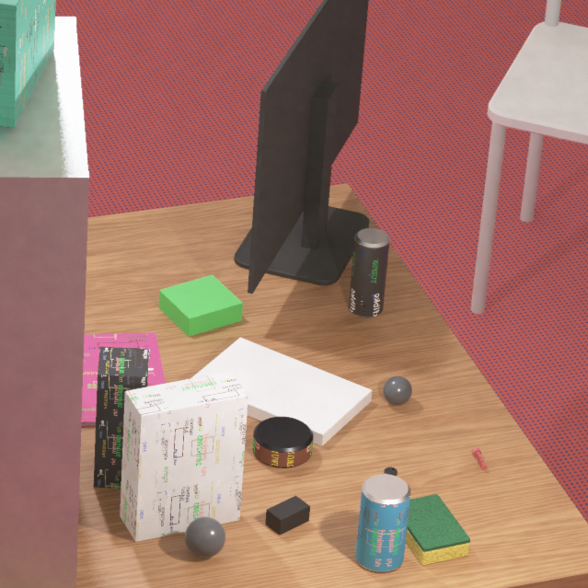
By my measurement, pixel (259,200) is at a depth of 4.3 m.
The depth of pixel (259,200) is 4.3 m.
